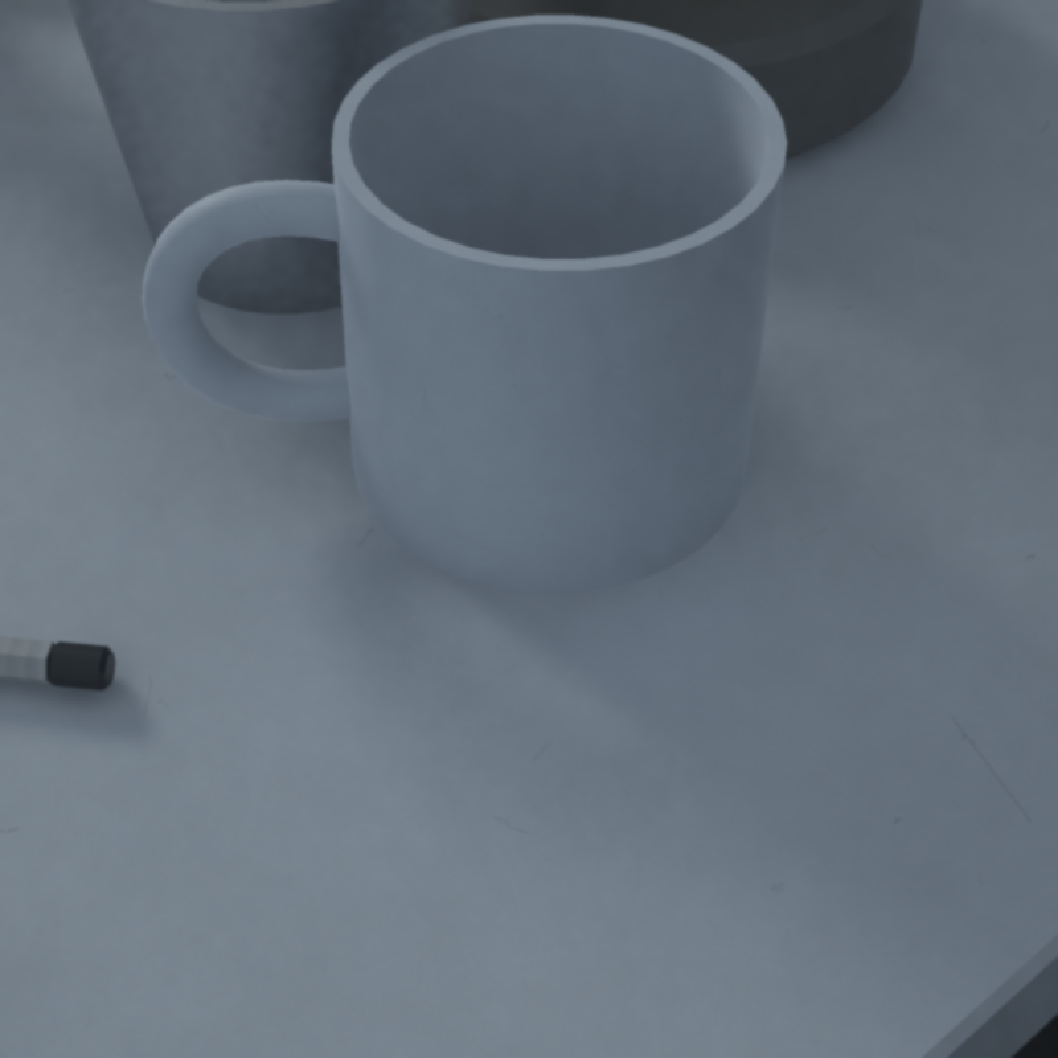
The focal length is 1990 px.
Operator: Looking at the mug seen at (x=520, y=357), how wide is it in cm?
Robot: roughly 11 cm
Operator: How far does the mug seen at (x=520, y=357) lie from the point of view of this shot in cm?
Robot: roughly 33.3 cm
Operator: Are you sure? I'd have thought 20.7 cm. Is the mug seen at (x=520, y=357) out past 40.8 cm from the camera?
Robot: no
